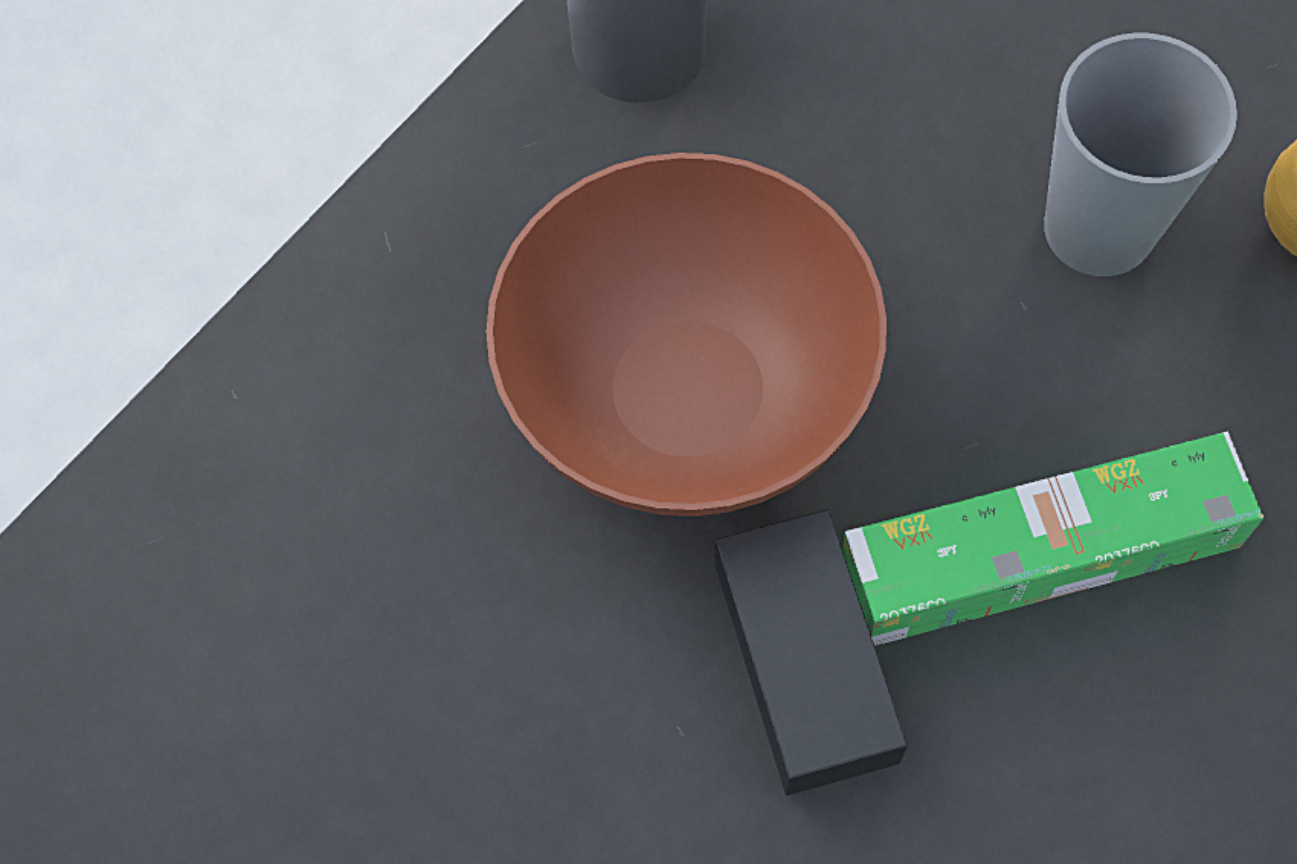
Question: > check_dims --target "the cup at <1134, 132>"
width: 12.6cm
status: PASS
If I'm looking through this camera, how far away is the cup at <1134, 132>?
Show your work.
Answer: Real size ≈ 12.6 cm (as stated)
Edge pixels: (1048, 241), (1192, 48)
Apparent size = sqrt((1192 - 1048)^2 + (241 - 48)^2) = 241 px
Focal length ≈ 1750 px
Distance = focal length * real size / apparent size = 1750 * 12.6 / 241 = 91.5 cm
